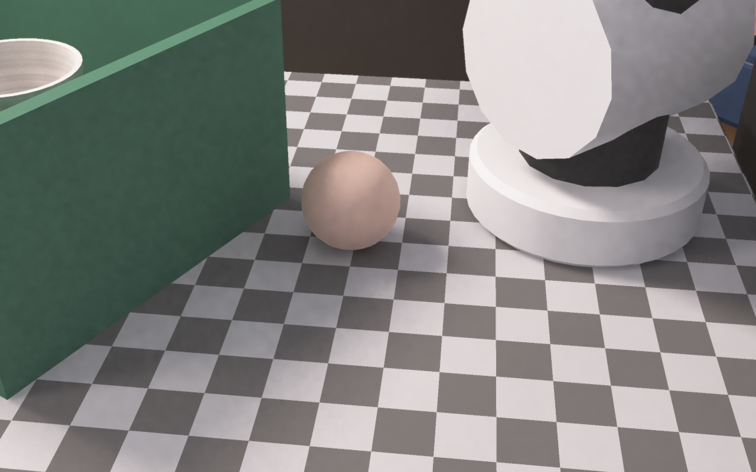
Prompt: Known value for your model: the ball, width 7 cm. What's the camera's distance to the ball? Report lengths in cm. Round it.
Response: 63

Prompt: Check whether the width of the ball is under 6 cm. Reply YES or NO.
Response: NO

